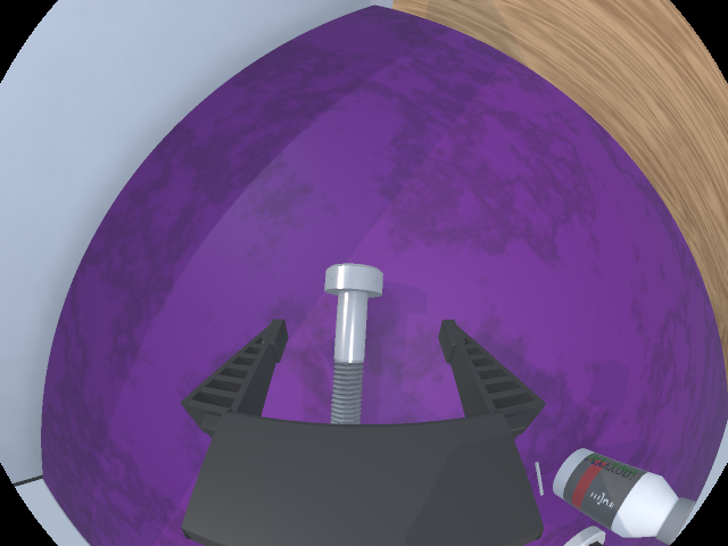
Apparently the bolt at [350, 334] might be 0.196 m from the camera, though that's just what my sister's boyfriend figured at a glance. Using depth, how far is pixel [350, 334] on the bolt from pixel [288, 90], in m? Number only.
0.221
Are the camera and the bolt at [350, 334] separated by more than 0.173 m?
No.
